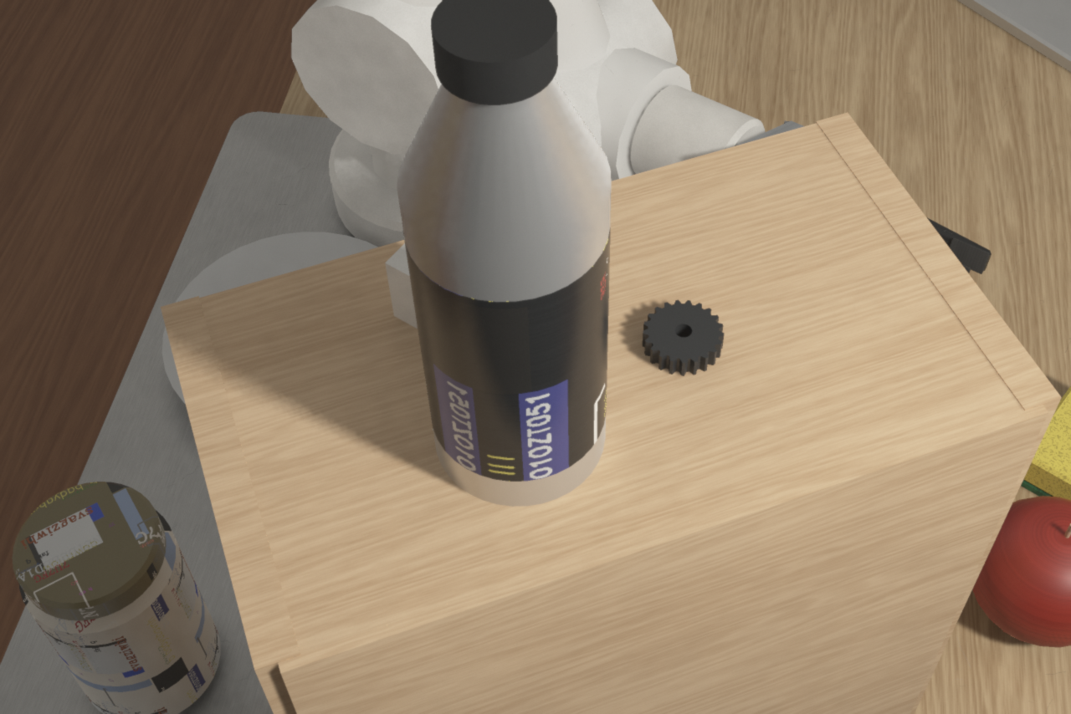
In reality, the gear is 2.8 cm wide.
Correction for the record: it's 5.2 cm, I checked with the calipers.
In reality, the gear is 5.2 cm wide.
